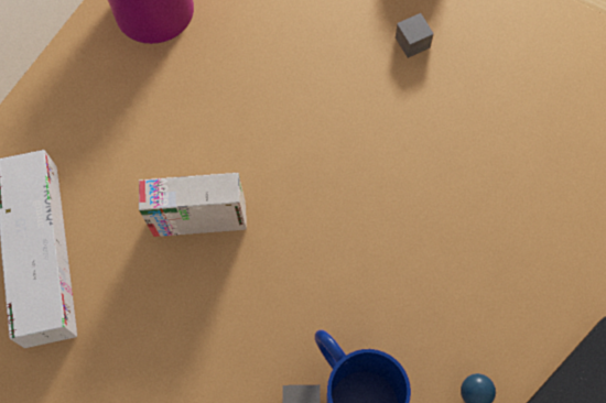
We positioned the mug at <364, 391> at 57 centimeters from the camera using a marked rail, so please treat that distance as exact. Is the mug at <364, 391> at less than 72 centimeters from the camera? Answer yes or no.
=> Yes
